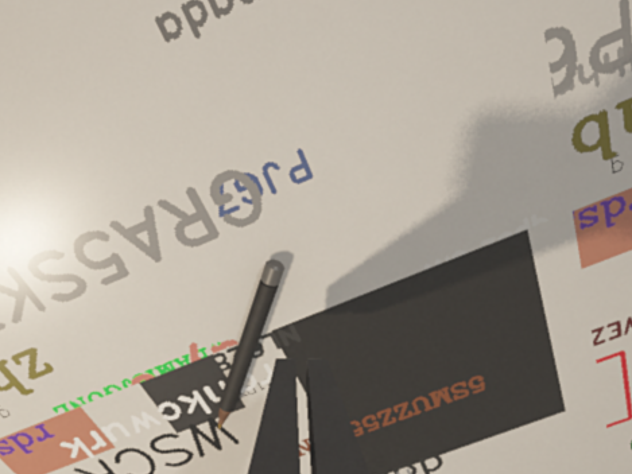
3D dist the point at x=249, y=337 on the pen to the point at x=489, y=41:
13.7 cm
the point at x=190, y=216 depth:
16.2 cm
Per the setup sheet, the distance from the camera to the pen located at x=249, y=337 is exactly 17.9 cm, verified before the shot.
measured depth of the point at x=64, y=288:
16.8 cm
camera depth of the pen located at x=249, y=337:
17.9 cm
